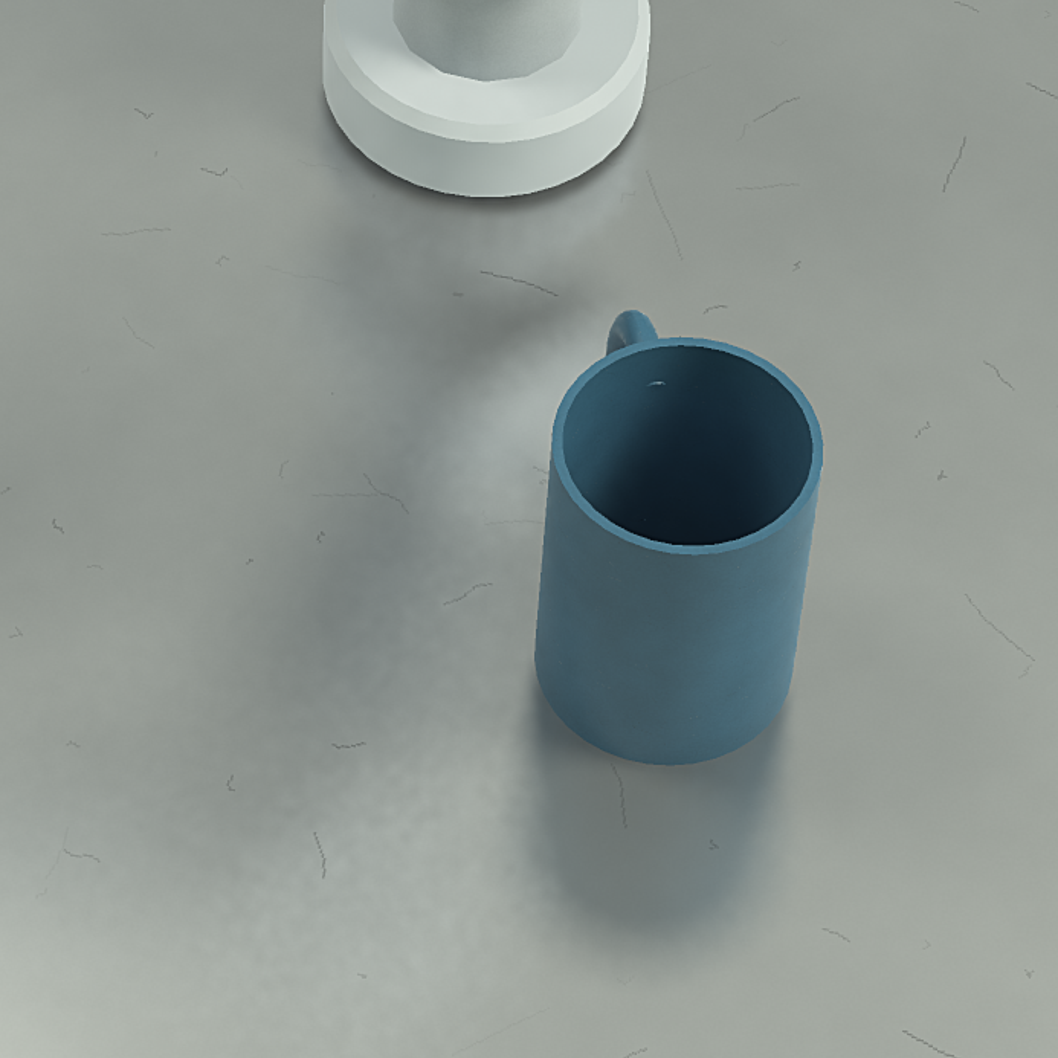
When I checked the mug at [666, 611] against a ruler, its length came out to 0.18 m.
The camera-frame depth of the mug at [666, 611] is 2.38 m.
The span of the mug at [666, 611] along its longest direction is 0.18 m.
